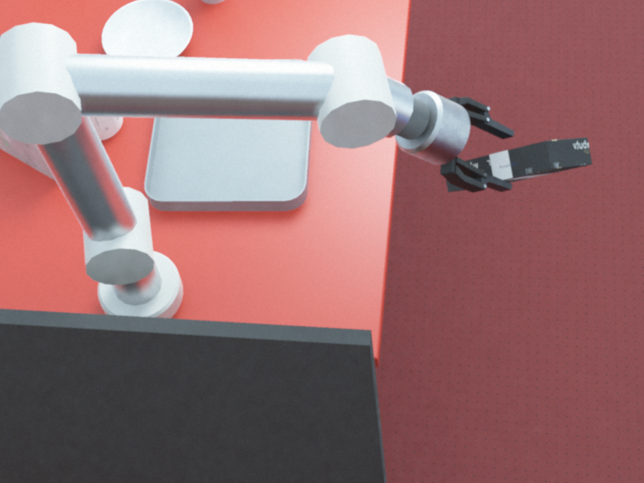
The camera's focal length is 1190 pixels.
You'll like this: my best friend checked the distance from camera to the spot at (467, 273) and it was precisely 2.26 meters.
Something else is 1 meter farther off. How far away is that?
3.26 meters

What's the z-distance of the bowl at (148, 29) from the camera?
approx. 1.63 meters

